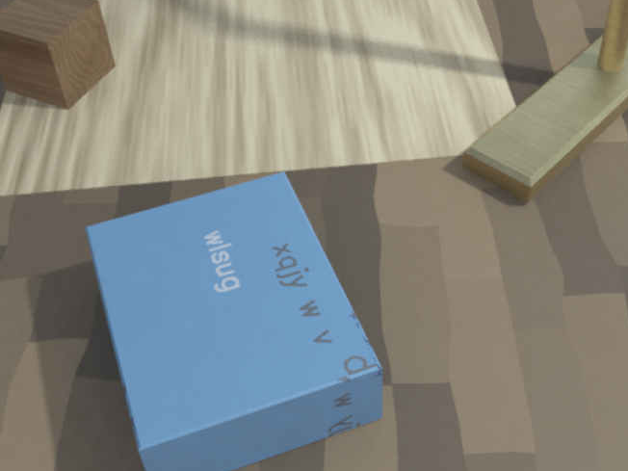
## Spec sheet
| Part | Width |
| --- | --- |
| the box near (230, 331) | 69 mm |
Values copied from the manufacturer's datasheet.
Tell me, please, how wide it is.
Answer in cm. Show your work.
True span ≈ 6.9 cm (your figure)
So the width is 6.9 cm.
